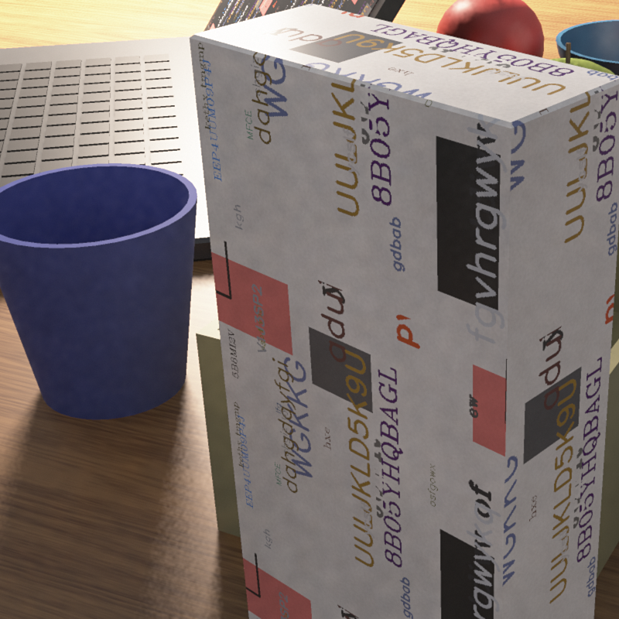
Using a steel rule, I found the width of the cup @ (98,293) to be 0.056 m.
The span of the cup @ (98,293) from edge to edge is 0.056 m.
